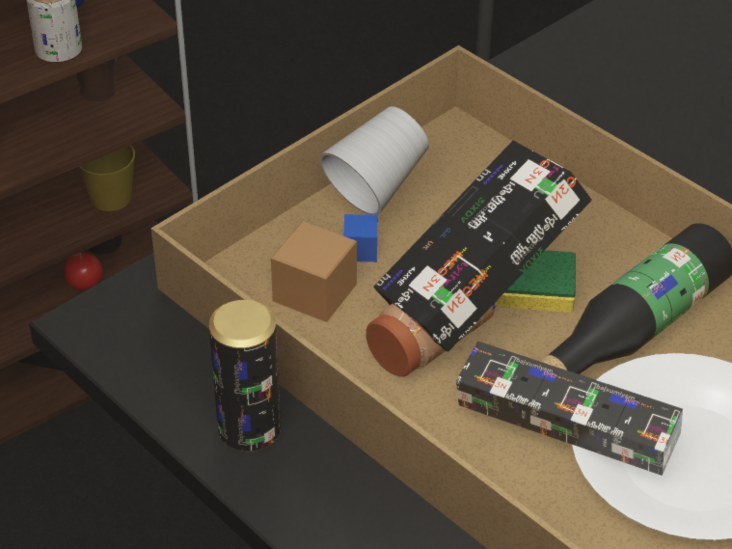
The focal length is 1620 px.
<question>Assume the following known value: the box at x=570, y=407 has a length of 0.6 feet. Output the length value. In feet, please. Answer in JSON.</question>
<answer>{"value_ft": 0.6}</answer>
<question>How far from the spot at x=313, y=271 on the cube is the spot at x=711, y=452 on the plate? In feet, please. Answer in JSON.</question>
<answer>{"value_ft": 1.2}</answer>
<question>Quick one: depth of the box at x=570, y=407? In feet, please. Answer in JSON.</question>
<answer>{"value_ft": 4.3}</answer>
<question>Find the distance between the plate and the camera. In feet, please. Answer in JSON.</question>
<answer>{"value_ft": 4.4}</answer>
